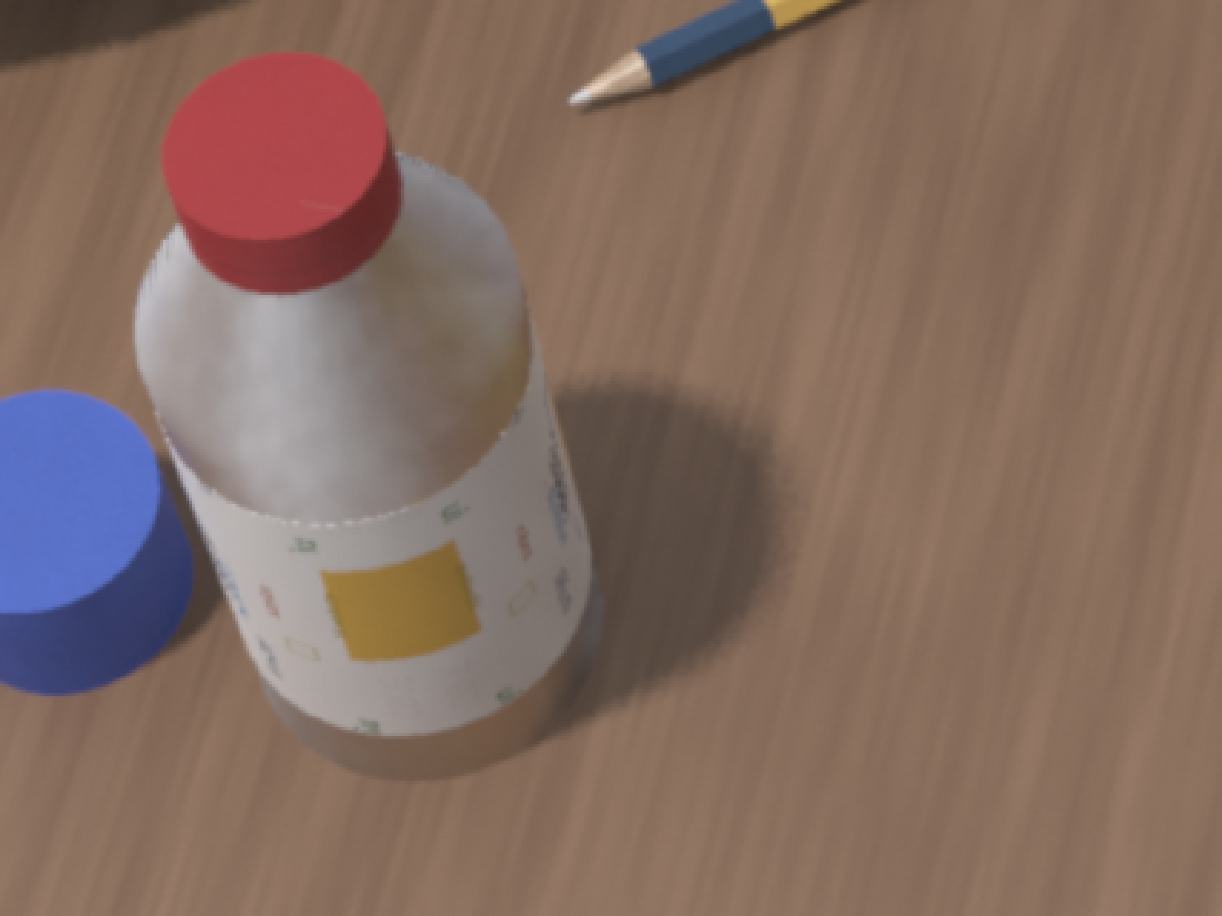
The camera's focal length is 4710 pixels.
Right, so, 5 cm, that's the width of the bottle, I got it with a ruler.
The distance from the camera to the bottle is 60 cm.
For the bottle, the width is 5 cm.
